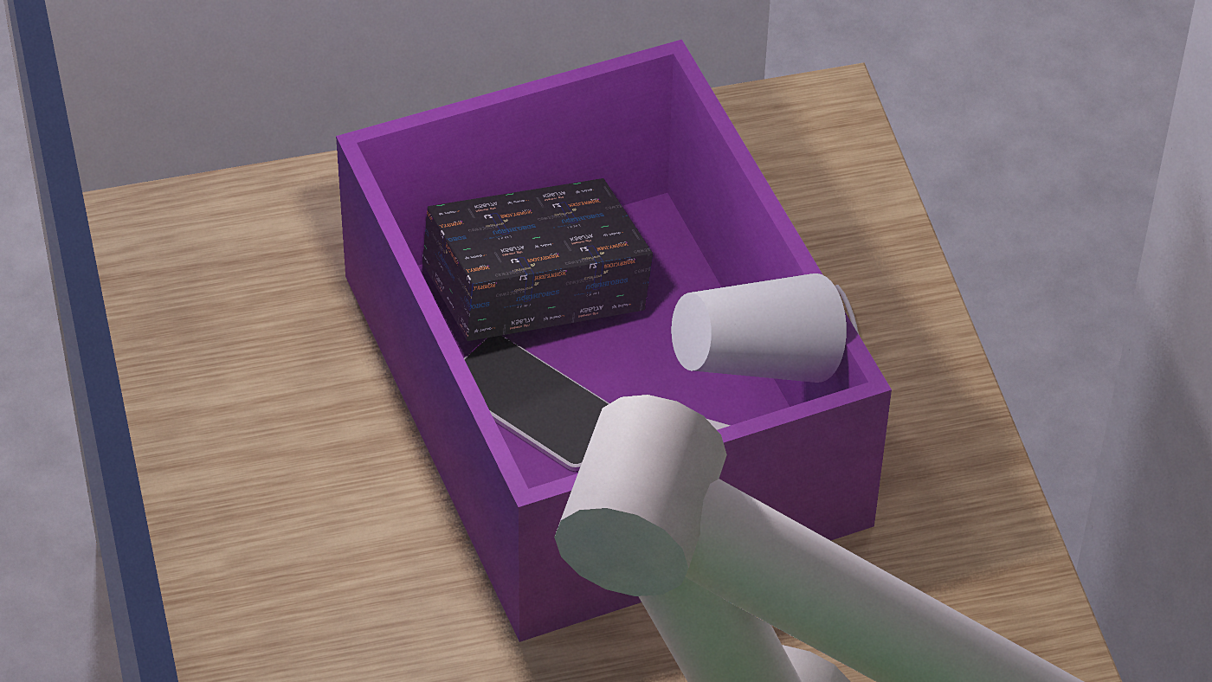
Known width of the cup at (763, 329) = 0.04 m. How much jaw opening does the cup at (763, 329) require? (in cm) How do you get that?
Actual size ~ 4.0 cm (from the question)
No estimate is needed, so the answer is 4.0 cm.
